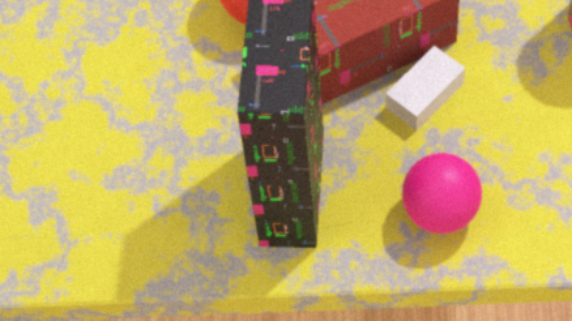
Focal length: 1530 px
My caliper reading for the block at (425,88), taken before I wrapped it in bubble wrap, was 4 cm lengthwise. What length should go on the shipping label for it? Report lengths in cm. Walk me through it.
True size = 4.0 cm, as given
No estimate is needed, so the answer is 4.0 cm.
